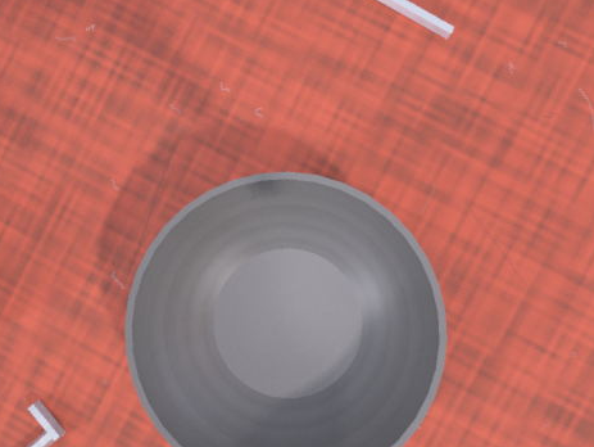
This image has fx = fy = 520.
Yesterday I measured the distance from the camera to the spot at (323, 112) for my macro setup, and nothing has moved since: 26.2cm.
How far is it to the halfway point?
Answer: 13.1cm.
